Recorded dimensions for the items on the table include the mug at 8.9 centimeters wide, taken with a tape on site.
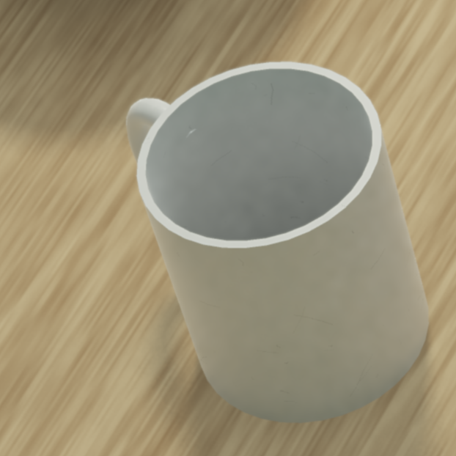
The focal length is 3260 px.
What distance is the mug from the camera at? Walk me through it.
Actual size = 8.9 cm (your figure)
Edges: (168, 273), (402, 211)
Size in pixels = √((402 − 168)² + (273 − 211)²) = 242 px
Depth = focal length × actual size ÷ size in pixels = 3260 × 8.9 ÷ 242 = 119.9 cm
